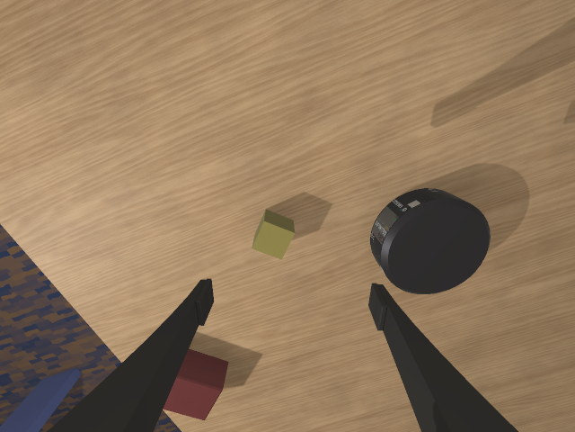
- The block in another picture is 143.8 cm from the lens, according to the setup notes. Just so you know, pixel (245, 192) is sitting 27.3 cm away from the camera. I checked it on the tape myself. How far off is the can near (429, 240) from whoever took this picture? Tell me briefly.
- The can near (429, 240) is at a depth of 25 cm.
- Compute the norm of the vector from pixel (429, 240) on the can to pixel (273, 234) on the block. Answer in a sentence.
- The vector from pixel (429, 240) on the can to pixel (273, 234) on the block has a length of 14.7 cm.
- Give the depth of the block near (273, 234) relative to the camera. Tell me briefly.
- The depth of the block near (273, 234) is 25.6 cm.
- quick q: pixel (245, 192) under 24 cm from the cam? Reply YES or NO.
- NO
